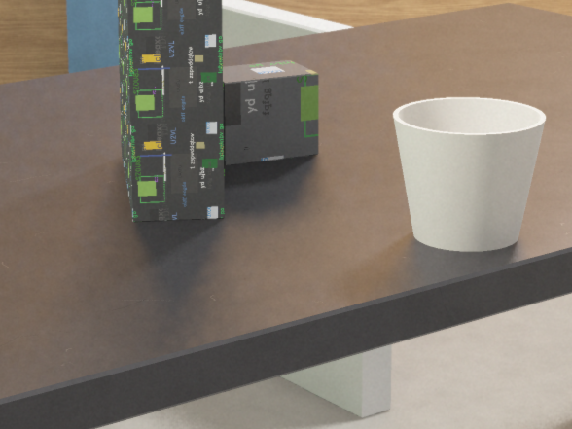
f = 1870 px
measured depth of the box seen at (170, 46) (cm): 115.8
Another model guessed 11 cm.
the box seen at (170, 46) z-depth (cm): 115.8
